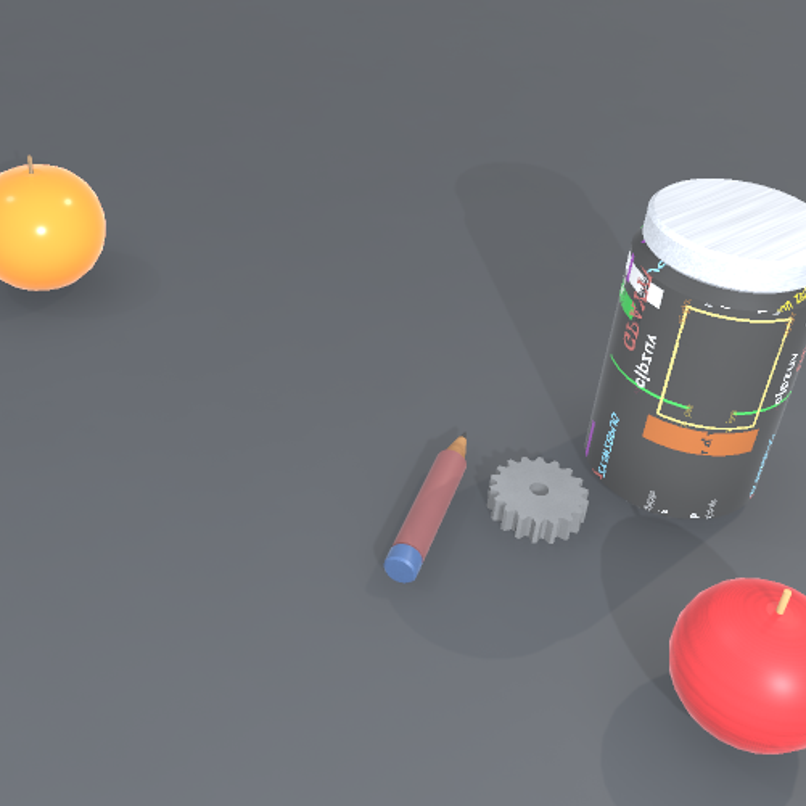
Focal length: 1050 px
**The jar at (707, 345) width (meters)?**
0.077 metres

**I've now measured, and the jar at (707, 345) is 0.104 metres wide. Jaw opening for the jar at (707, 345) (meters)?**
0.104 metres

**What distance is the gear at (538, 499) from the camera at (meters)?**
0.636 metres

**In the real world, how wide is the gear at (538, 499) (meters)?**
0.058 metres

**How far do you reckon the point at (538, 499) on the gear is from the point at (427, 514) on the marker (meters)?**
0.072 metres

